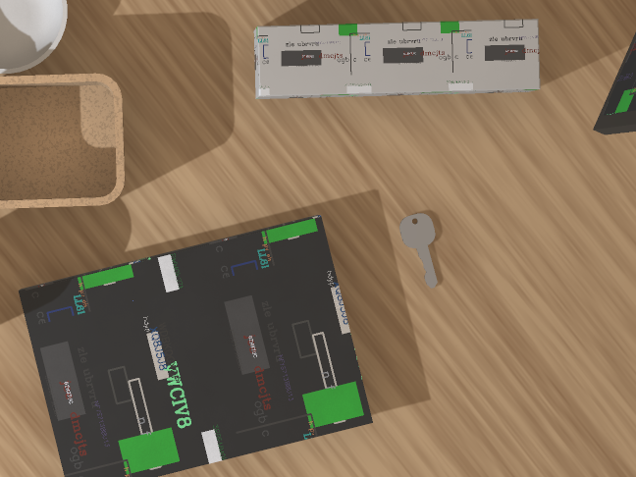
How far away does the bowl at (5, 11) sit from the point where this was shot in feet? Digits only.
4.2
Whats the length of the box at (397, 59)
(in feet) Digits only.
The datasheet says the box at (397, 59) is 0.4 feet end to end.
0.4
